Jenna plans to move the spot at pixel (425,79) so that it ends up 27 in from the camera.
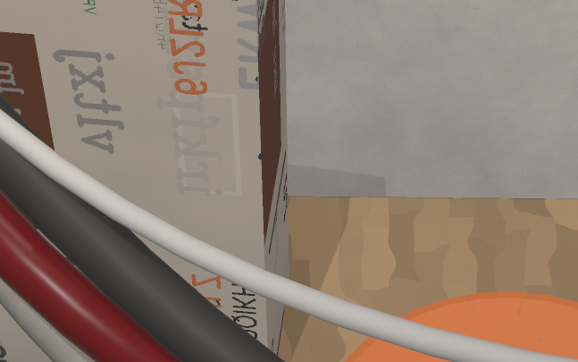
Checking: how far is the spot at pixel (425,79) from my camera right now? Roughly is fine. 29 in
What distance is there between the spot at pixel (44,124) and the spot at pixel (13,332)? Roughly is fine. 4 in
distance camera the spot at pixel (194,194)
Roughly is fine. 19 in
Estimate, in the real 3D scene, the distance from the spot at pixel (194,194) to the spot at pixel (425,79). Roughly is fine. 11 in
